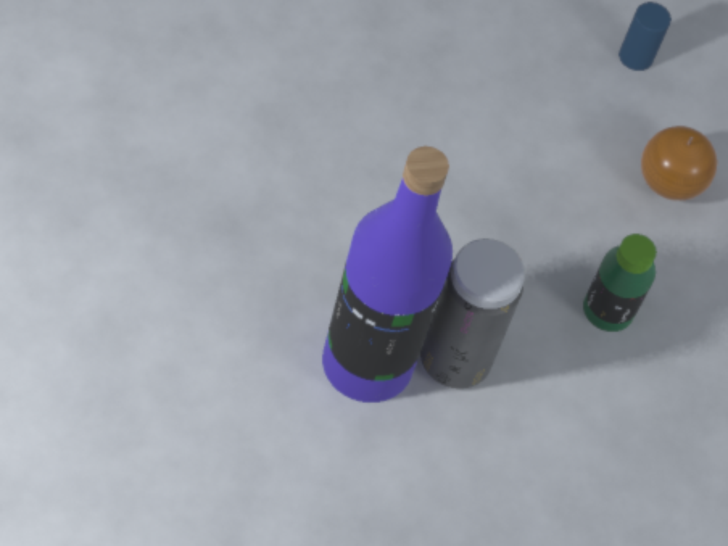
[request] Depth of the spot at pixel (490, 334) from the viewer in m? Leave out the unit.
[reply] 1.62
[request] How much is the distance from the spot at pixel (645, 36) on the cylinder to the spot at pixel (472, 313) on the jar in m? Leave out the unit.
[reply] 0.39
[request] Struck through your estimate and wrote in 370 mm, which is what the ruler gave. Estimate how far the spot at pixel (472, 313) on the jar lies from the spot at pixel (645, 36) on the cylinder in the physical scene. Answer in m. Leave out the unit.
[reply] 0.37
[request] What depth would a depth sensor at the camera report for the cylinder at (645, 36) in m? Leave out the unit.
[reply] 1.76
